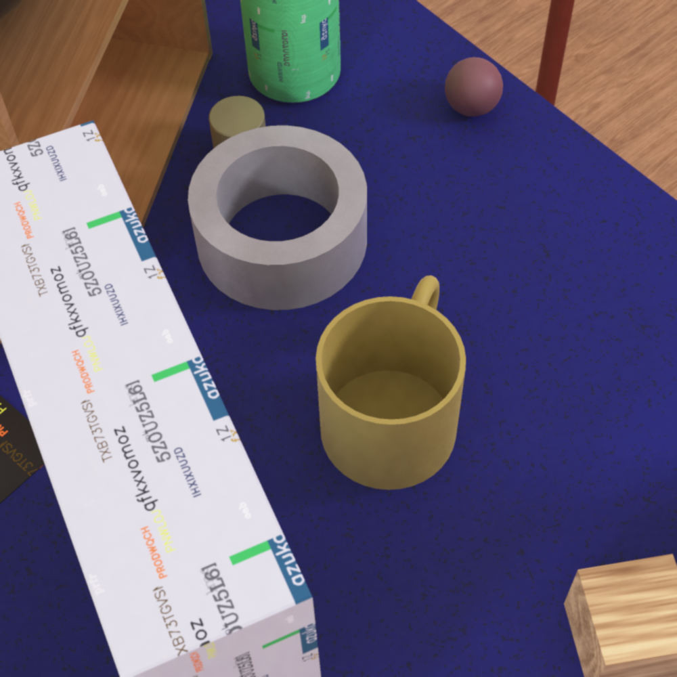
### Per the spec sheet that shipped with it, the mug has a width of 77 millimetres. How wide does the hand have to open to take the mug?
77 millimetres

